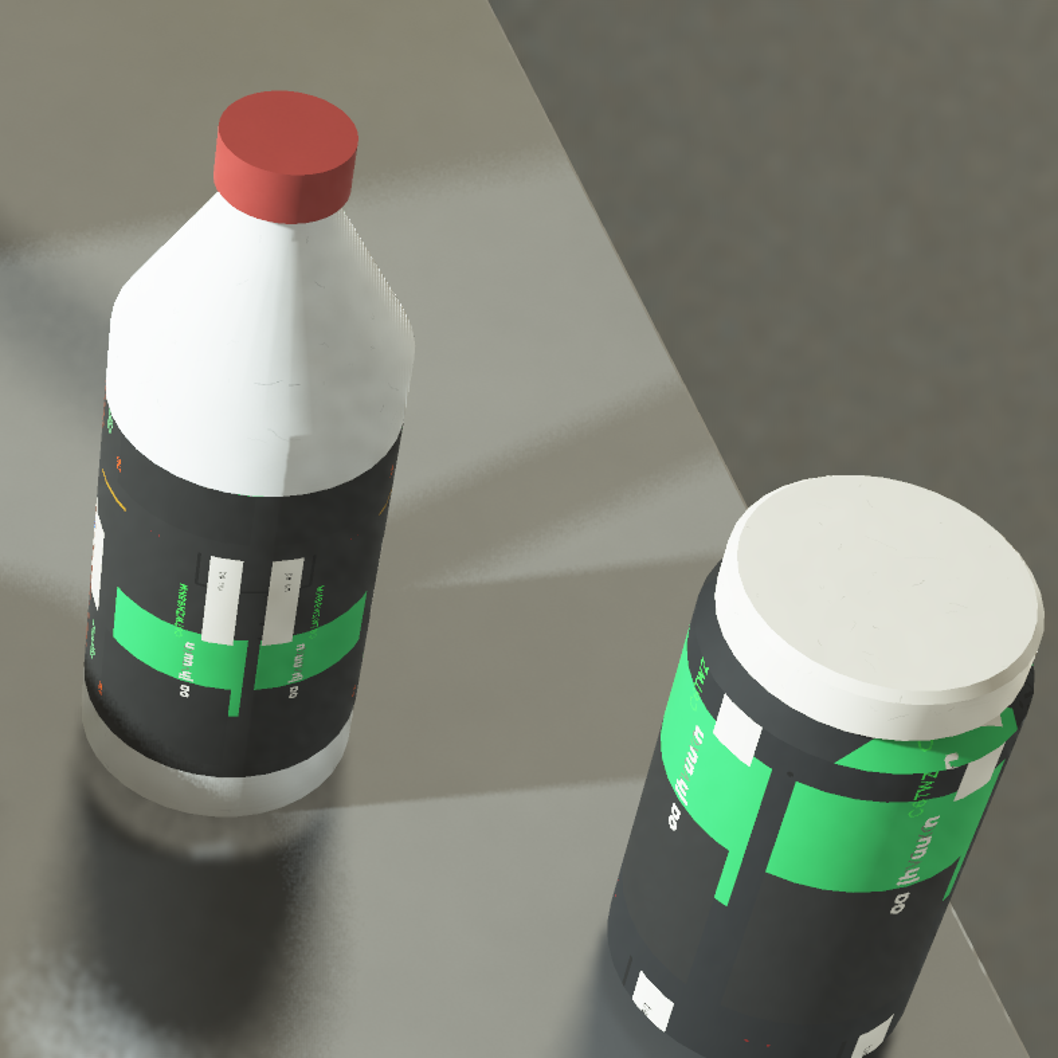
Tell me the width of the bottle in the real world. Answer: 0.067 meters
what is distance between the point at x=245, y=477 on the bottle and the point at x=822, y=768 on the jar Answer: 0.141 meters
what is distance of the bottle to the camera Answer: 0.638 meters
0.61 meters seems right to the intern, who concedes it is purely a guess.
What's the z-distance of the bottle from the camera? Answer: 0.638 meters
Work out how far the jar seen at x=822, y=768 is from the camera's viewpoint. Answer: 0.6 meters
